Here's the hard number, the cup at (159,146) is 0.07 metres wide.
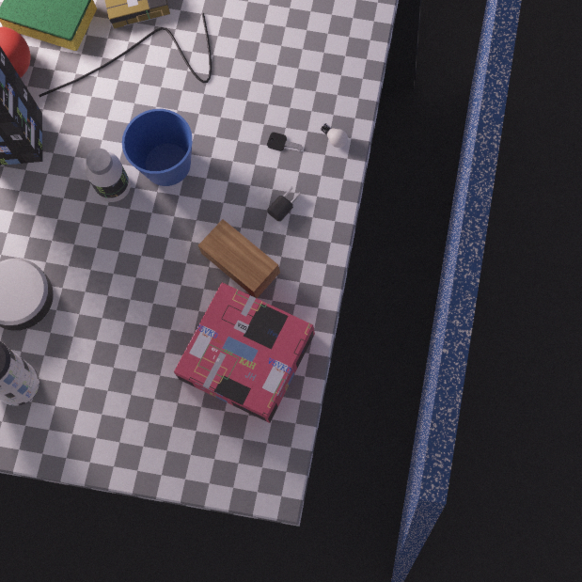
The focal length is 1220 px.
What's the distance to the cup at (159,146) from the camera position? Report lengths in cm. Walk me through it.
Real size = 7.0 cm, as given
Edges: (122, 147), (191, 147)
Size in pixels = 191 - 122 = 69 px
Distance from the camera = focal length * real size / size in pixels = 1220 * 7.0 / 69 = 123.8 cm
